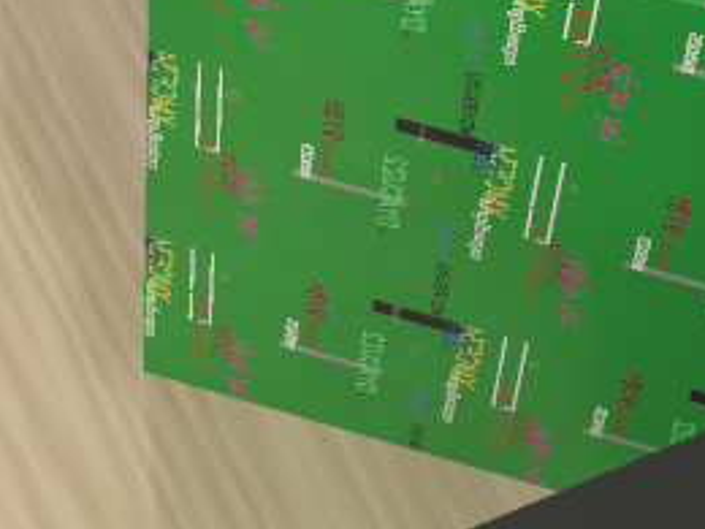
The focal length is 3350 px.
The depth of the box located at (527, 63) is 25.4 inches.
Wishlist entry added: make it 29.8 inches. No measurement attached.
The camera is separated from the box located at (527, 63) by 25.4 inches.
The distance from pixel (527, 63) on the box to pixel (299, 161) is 2.8 inches.
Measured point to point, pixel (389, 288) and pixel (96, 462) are 3.7 inches apart.
